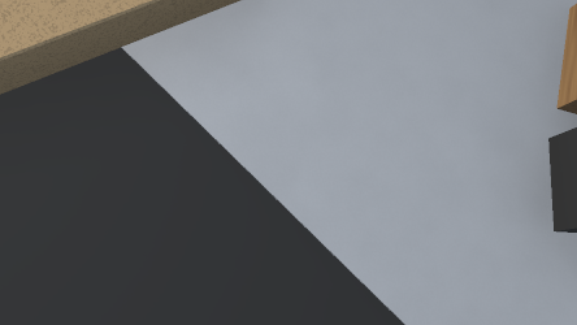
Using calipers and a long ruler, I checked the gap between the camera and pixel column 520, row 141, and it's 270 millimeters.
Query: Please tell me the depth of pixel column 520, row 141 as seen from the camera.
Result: It's 270 millimeters away.
